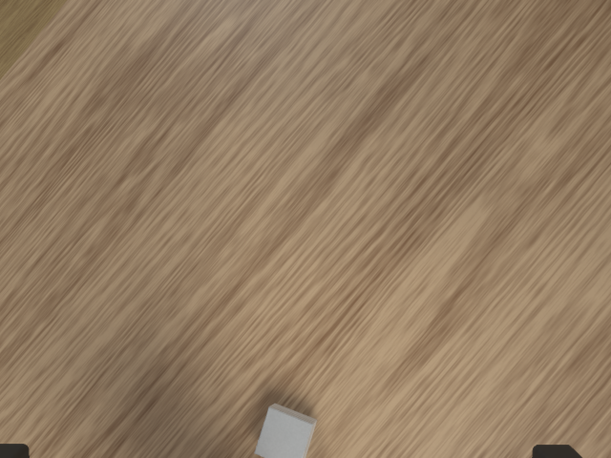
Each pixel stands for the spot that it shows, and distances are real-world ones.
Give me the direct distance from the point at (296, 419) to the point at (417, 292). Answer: They're about 72 millimeters apart.
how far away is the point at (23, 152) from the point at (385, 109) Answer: The distance is about 187 millimeters.
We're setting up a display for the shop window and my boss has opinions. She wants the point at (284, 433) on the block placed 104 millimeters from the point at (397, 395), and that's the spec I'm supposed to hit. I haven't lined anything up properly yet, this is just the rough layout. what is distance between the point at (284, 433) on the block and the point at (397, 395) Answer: roughly 48 millimeters
